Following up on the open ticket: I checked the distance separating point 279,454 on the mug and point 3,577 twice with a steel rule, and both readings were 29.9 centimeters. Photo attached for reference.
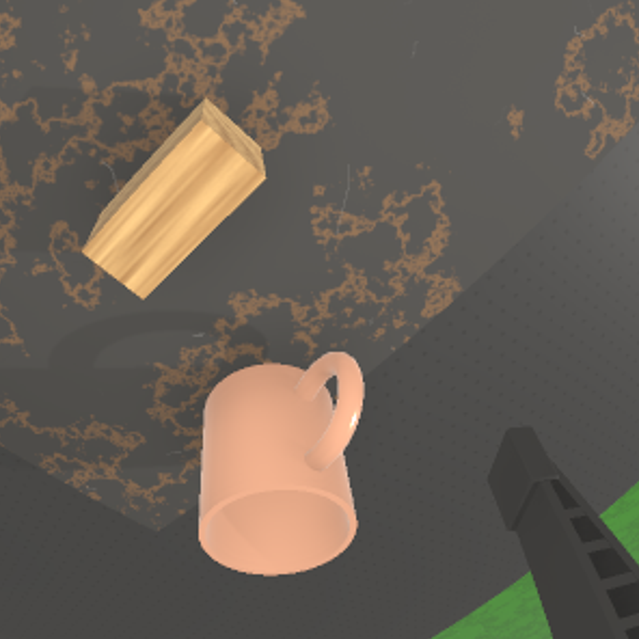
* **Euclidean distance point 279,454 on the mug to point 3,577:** 29.9 centimeters
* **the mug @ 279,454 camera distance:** 22.5 centimeters
